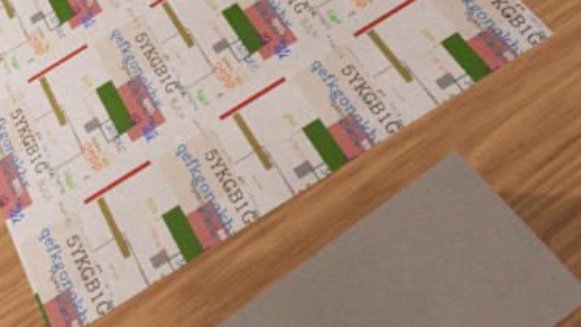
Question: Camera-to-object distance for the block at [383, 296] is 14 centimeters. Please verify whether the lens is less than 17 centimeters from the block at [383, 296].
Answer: Yes.

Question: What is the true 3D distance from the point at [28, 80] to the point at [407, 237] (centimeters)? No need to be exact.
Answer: 20

